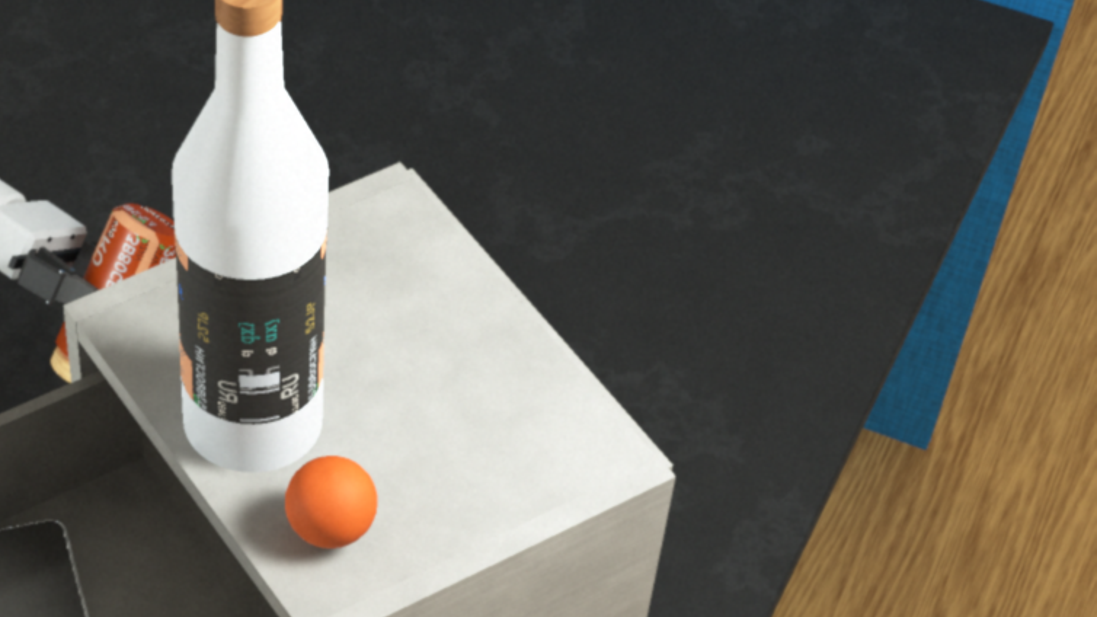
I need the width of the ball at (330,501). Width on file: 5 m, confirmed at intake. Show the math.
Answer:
5 m can't be right, so I'll go by the picture.
Distance: about 130.8 cm
Opposite edges: (298, 534), (363, 469)
Span in the image = sqrt((363 - 298)^2 + (534 - 469)^2) = 92 px
Focal length: about 2540 px
Physical span = distance * span in the image / focal length = 130.8 * 92 / 2540 = 4.7 cm
